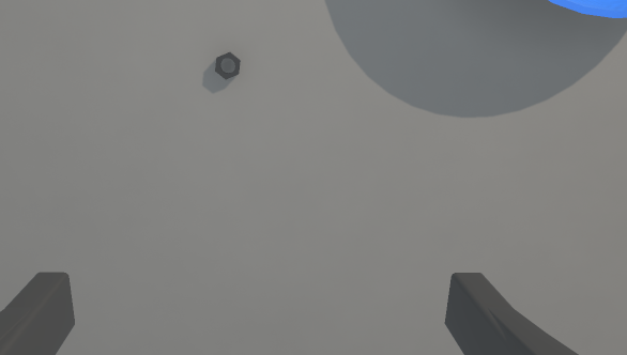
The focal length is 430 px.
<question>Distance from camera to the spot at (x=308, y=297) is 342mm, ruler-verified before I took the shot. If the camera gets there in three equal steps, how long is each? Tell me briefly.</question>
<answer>That would be 114mm.</answer>
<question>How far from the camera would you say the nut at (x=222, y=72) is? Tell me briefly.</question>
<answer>The depth is 274mm.</answer>
